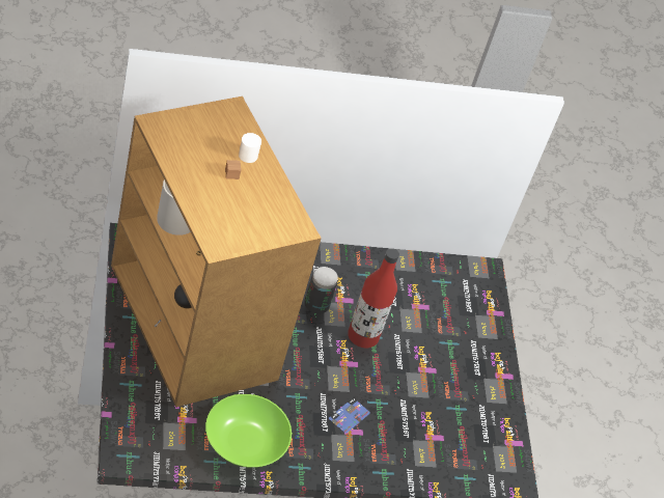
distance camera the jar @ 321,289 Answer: about 3.8 metres
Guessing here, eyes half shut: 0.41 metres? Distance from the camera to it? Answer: about 3.8 metres
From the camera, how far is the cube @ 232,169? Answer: about 3.38 metres
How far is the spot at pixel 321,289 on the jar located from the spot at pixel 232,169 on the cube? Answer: about 0.52 metres
